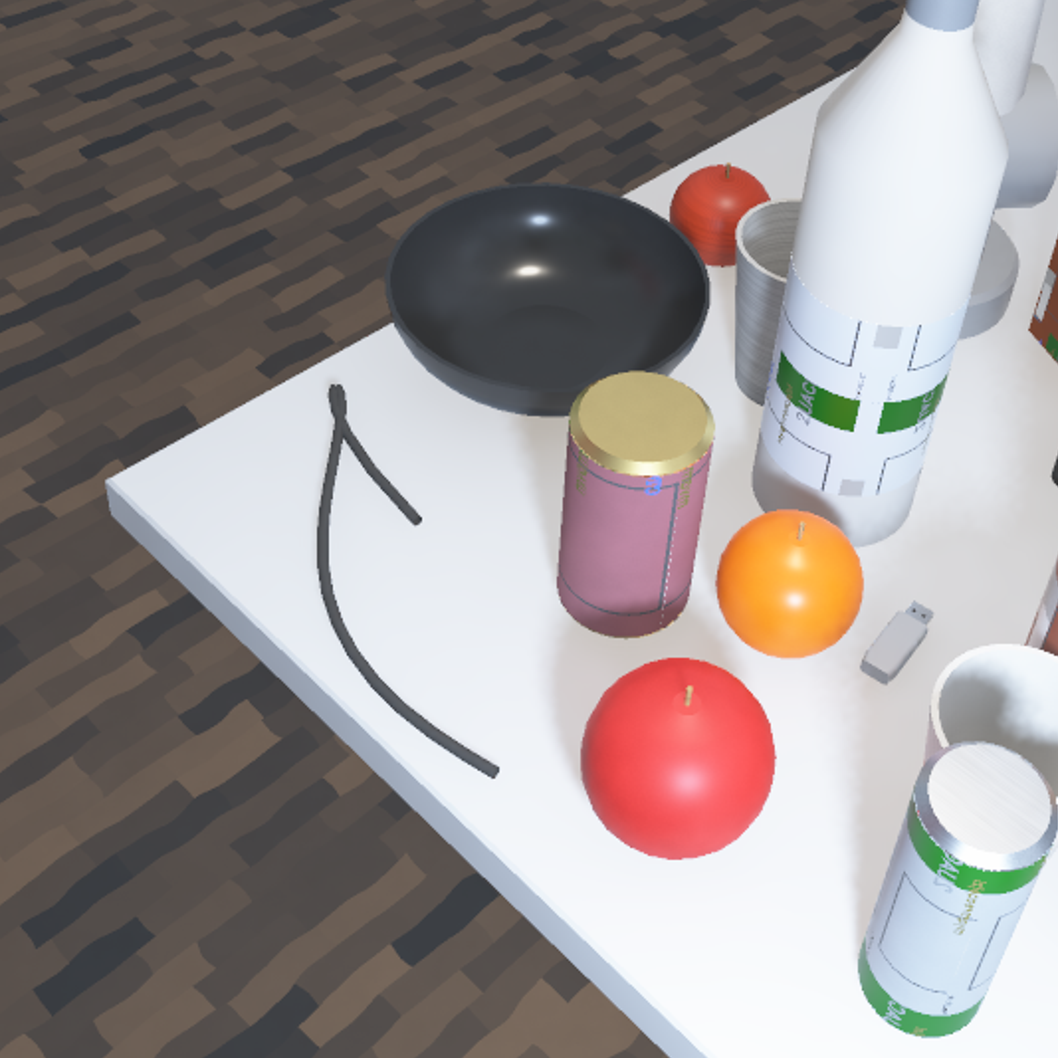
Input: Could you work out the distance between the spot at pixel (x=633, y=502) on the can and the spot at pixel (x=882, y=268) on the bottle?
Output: About 0.152 m.
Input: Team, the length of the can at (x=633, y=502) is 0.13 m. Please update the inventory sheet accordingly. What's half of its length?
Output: That would be 0.065 m.
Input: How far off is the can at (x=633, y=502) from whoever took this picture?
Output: The depth is 0.728 m.
